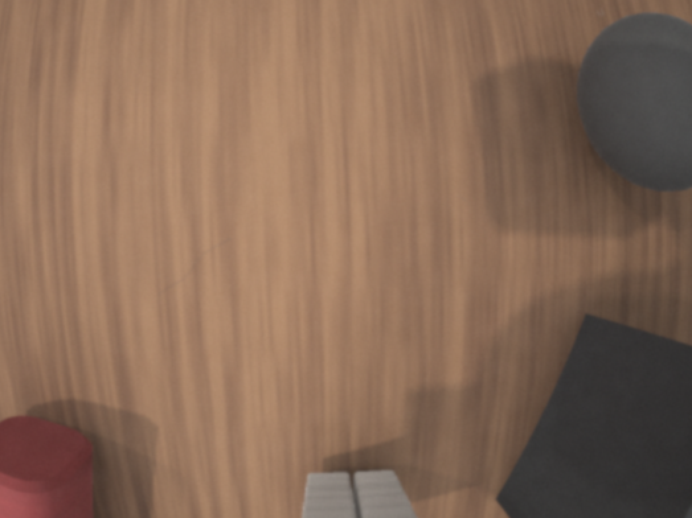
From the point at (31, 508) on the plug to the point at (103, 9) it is 11 cm.
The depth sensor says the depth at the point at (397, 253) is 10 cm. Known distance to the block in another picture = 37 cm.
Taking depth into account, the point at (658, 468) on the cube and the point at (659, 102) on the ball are 7 cm apart.
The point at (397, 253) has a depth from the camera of 10 cm.
